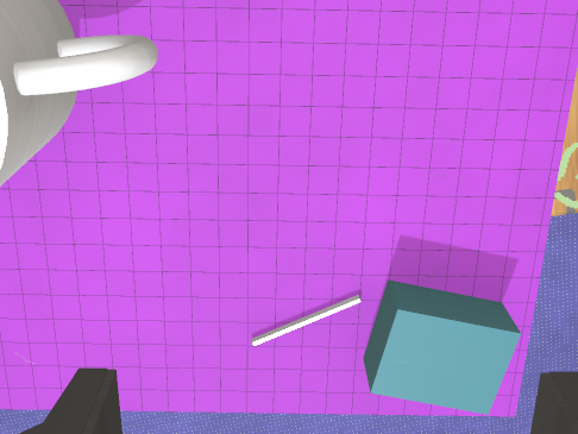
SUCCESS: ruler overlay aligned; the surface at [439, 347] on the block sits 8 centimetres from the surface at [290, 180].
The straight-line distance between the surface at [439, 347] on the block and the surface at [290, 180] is 8 centimetres.
